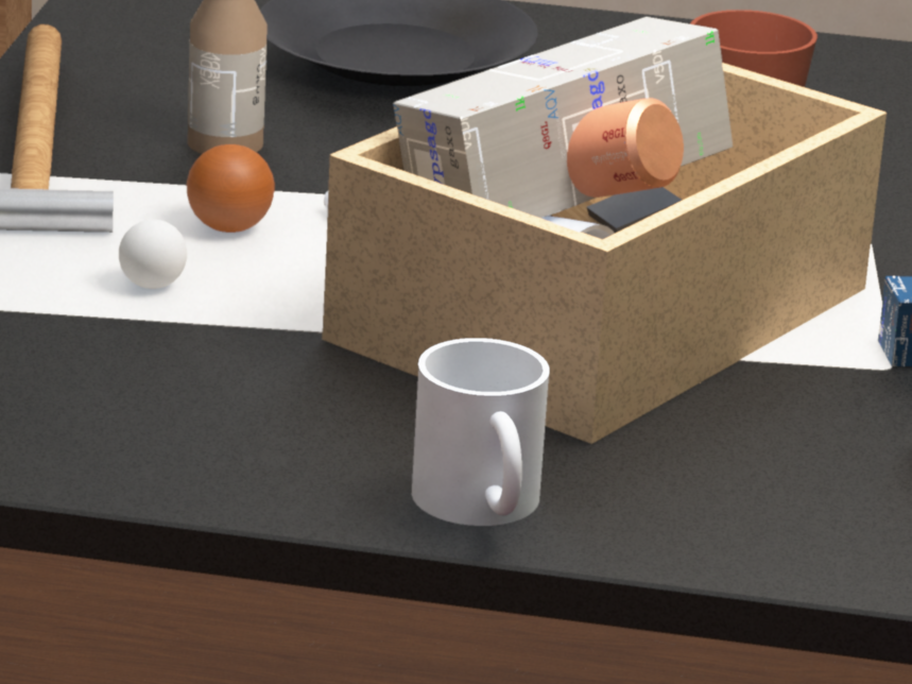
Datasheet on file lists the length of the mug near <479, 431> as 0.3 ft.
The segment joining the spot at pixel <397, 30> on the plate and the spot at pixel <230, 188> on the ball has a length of 1.2 ft.
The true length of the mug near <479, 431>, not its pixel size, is 0.3 ft.
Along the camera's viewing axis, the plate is 7.2 ft out.
